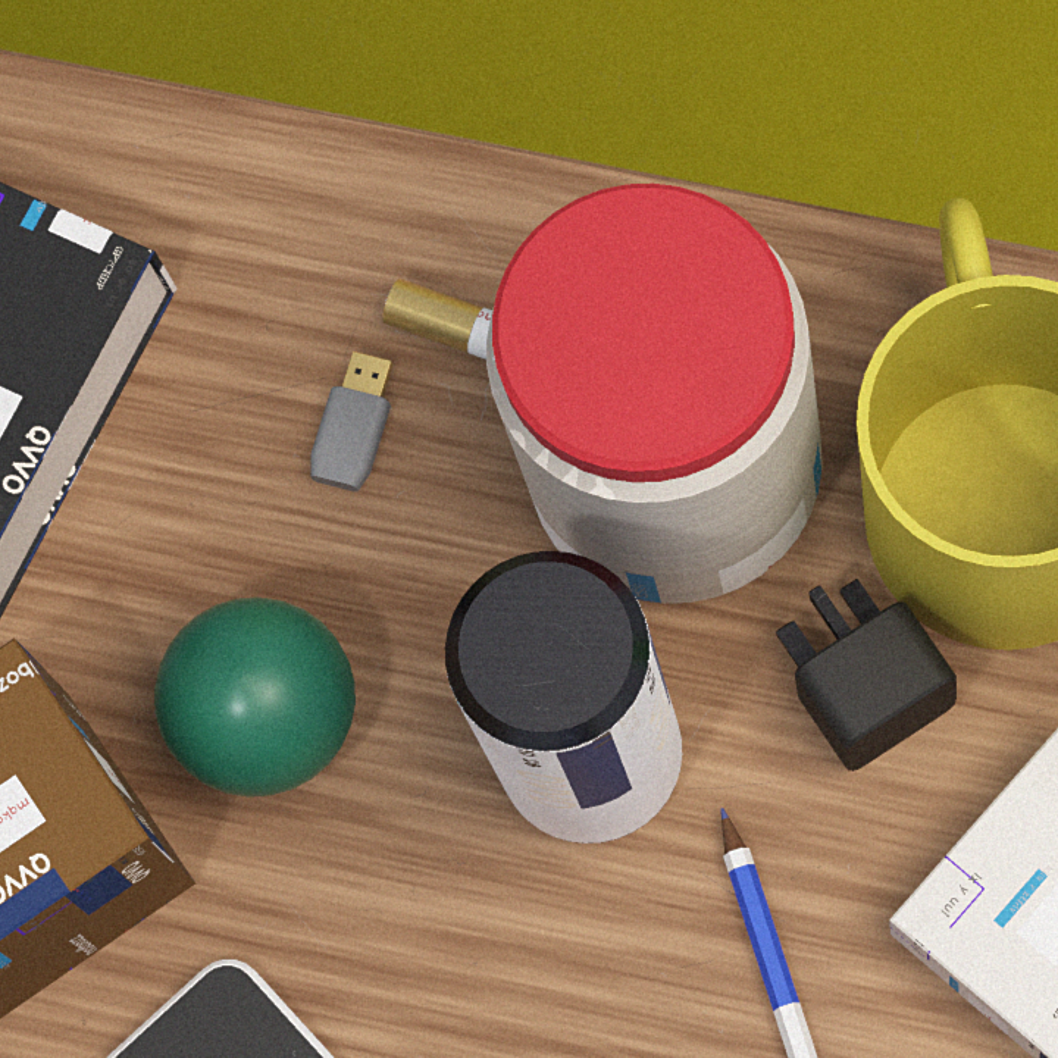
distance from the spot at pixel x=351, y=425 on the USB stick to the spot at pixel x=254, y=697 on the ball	10 centimeters.
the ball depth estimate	110 centimeters.
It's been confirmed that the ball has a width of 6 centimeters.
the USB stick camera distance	126 centimeters.
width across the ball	6 centimeters.
